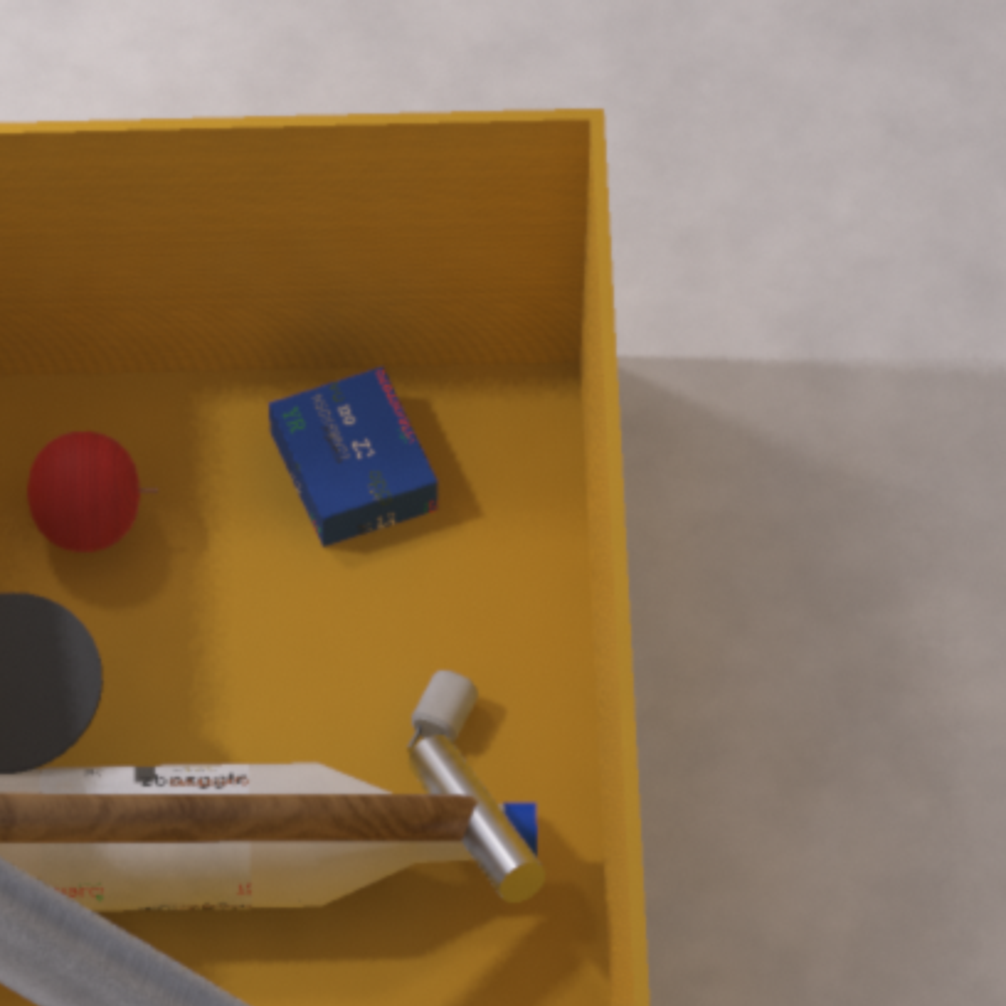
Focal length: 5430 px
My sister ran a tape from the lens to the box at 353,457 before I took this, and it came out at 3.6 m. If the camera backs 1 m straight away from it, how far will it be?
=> 4.6 m
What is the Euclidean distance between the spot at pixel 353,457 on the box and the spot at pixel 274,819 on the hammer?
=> 0.38 m
